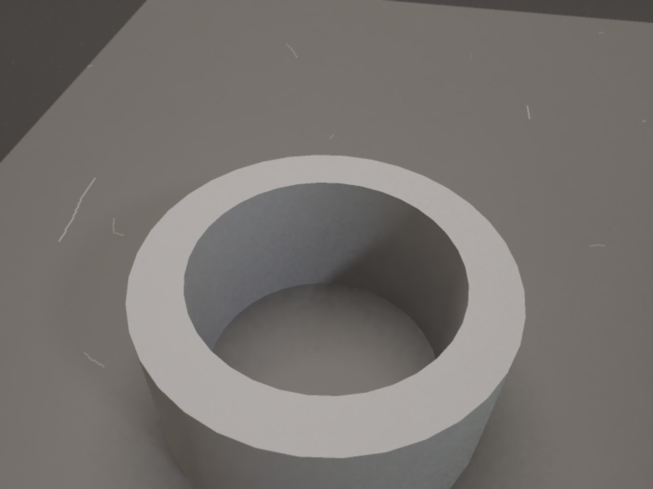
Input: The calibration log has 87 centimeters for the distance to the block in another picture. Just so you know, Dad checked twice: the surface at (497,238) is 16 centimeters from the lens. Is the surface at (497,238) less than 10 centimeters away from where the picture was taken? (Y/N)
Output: N.
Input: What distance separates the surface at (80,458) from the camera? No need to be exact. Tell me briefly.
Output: 16 centimeters.
